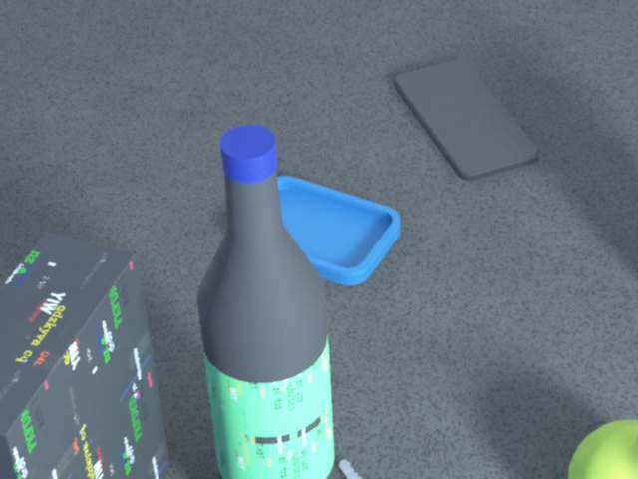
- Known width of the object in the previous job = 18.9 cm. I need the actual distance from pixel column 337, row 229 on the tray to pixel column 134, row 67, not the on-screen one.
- 29.7 cm.
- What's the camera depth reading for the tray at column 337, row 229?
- 124.1 cm.
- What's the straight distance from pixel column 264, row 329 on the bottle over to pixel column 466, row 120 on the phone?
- 48.9 cm.
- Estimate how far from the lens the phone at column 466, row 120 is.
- 133.1 cm.
